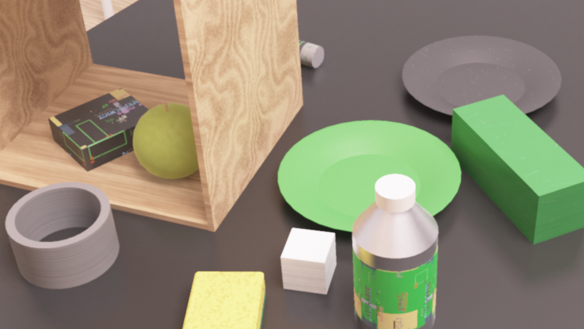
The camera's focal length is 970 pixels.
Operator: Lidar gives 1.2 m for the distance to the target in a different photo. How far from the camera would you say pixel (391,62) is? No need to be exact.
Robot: 1.13 m.
